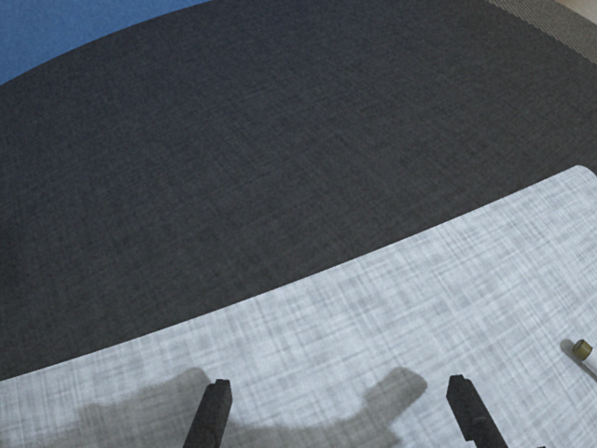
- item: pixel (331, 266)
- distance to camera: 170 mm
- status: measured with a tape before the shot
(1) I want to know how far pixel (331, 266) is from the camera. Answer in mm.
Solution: 170 mm.
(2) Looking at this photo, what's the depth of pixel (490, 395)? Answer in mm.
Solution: 132 mm.
